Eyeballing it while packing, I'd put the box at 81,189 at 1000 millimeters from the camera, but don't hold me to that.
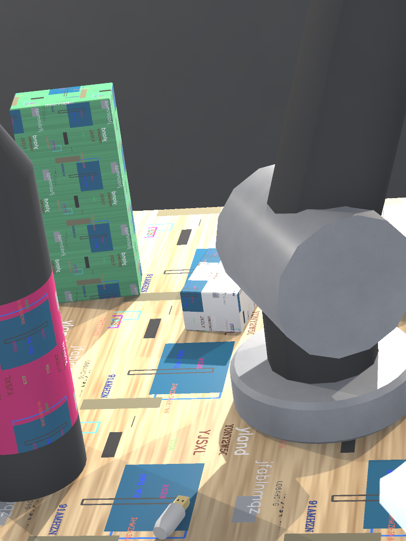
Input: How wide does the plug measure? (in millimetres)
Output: Just about 13 millimeters.
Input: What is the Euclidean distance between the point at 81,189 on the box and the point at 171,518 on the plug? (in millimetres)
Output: It's about 372 millimeters.
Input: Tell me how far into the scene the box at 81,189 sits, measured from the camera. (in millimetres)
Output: It's 1290 millimeters away.
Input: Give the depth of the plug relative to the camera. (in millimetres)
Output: Approximately 1013 millimeters.
